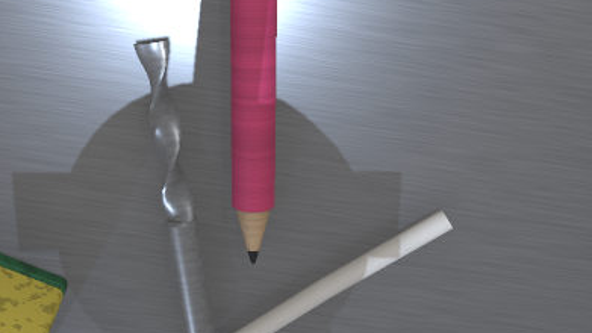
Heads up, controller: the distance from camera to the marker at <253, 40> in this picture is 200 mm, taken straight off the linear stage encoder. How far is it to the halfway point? 100 mm.
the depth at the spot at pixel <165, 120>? 212 mm.
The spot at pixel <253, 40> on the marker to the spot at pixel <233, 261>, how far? 75 mm.
